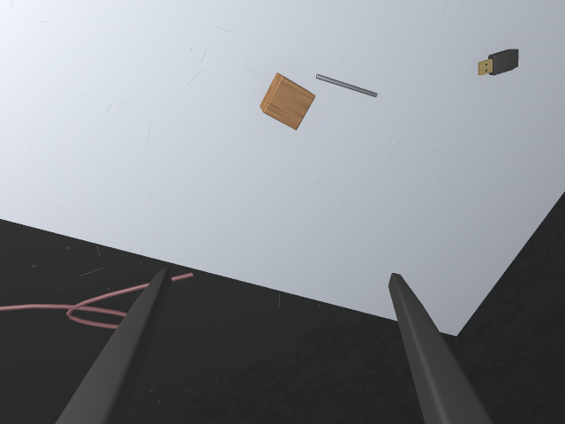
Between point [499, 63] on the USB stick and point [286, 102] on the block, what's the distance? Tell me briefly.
That's roughly 8.3 in.
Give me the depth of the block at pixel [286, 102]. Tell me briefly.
The depth is 12.5 in.
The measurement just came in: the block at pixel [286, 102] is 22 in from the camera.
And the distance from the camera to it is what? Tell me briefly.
22 in.
